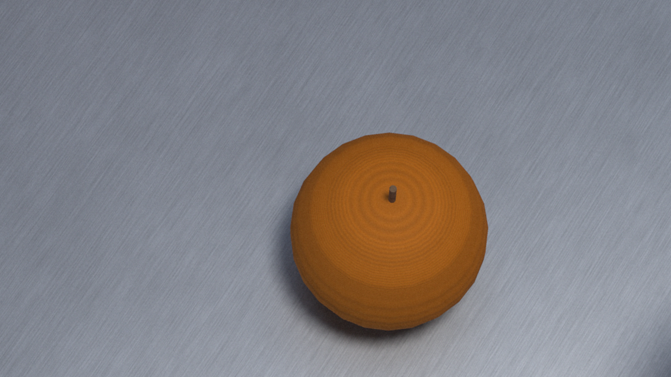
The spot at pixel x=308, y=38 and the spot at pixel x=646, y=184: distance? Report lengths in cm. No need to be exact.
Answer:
That's roughly 14 cm.
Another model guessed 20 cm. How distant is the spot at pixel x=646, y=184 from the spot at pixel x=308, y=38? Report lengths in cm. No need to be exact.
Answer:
My estimate is 14 cm.
